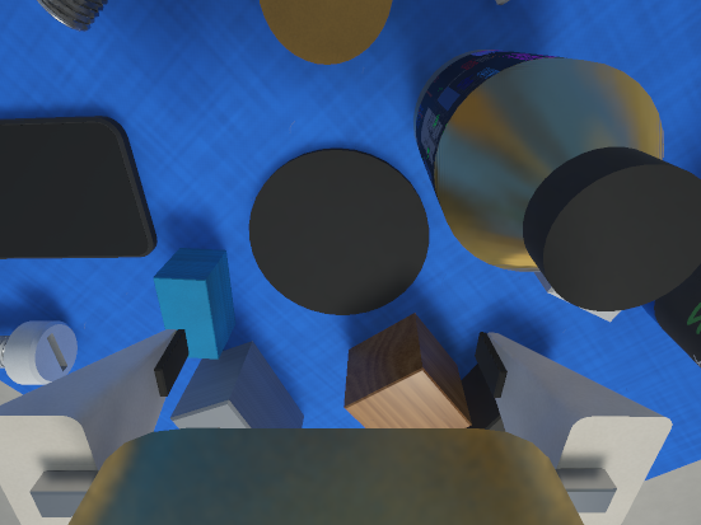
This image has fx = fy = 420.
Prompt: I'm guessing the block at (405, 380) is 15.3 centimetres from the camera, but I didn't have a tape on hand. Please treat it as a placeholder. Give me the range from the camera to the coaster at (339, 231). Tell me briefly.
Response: Approximately 22.3 centimetres.

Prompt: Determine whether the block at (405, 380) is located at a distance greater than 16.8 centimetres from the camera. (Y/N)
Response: Y.

